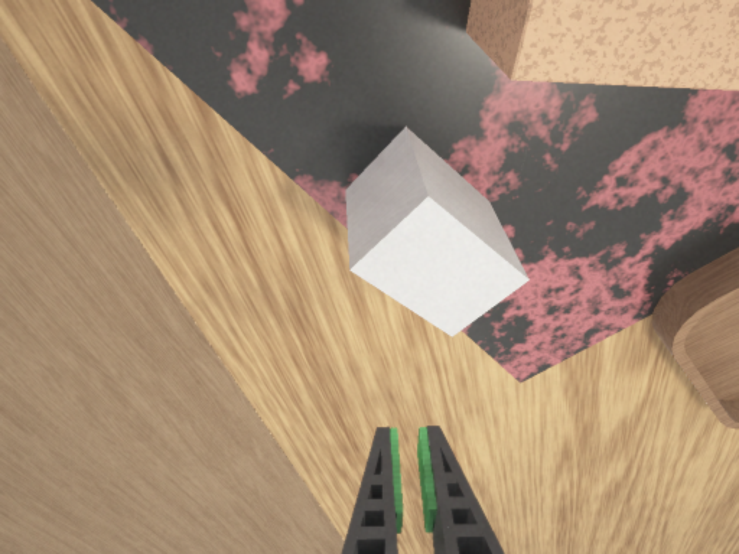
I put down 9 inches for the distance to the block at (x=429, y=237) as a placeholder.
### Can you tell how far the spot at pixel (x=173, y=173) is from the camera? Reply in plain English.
I'd say 9.6 inches.

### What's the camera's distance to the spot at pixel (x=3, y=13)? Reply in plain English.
7.6 inches, roughly.

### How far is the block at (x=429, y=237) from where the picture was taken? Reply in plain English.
It's roughly 7.6 inches from the lens.

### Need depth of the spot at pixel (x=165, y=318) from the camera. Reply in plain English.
The spot at pixel (x=165, y=318) sits about 62 inches away.

